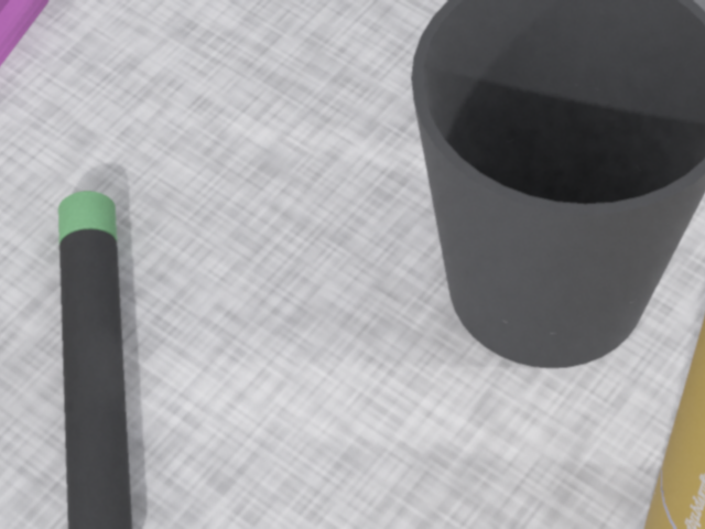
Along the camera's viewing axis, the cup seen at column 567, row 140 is 510 mm out.
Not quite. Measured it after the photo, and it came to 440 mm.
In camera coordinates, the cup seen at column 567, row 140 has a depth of 440 mm.
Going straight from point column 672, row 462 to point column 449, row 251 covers 80 mm.
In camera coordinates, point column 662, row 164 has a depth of 423 mm.
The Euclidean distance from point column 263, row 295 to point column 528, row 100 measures 83 mm.
